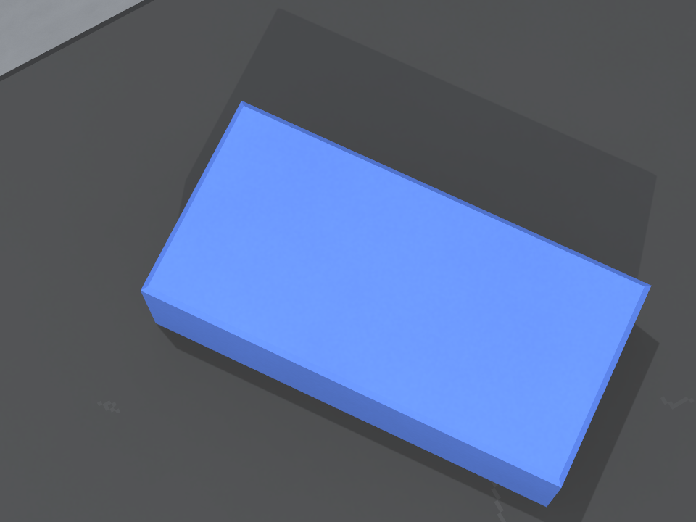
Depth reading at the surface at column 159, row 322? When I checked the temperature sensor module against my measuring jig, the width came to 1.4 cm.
approximately 31.8 cm
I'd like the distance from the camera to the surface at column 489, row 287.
approximately 29.7 cm
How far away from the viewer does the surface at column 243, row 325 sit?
approximately 29.5 cm
